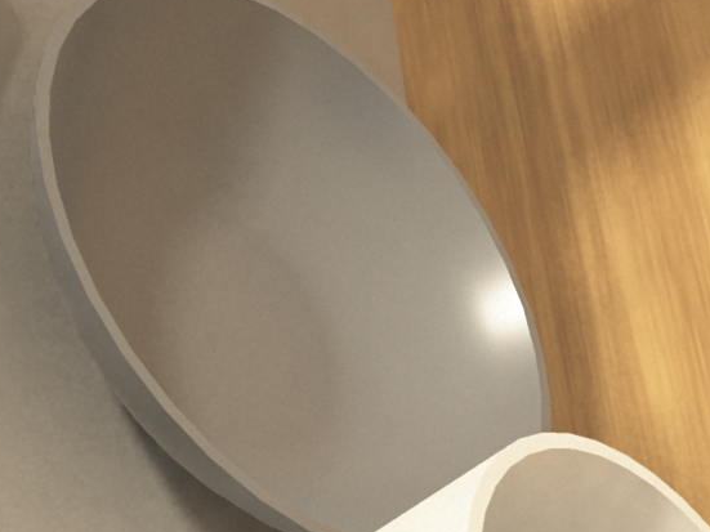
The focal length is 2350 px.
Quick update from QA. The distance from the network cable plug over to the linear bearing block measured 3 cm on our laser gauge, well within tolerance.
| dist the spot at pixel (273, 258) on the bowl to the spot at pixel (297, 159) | 2.6 cm |
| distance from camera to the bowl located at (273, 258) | 52.5 cm |
